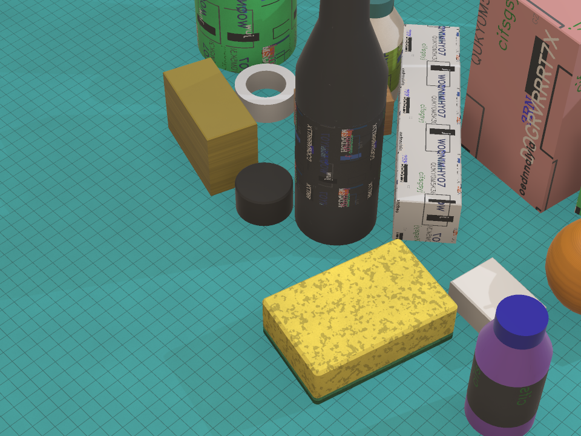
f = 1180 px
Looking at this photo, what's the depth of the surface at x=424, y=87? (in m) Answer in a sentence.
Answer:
The scene depth at the surface at x=424, y=87 is 0.897 m.
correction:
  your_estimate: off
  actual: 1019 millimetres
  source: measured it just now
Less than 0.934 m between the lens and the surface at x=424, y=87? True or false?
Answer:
false
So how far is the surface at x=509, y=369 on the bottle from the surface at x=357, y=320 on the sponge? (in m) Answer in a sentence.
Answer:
As the crow flies, the surface at x=509, y=369 on the bottle to the surface at x=357, y=320 on the sponge is 0.128 m.
